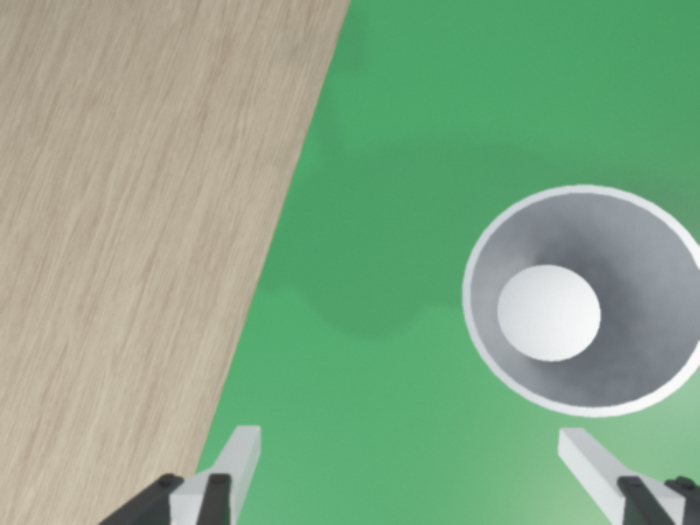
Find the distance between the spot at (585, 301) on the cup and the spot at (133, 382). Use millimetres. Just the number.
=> 1046
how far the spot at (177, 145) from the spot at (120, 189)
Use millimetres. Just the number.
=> 179
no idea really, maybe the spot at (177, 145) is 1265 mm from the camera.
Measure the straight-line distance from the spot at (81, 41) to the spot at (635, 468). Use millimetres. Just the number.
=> 1521
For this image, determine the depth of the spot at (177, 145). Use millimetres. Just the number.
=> 1150
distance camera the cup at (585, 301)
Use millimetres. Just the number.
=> 279
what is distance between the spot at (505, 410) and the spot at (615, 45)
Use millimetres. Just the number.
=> 236
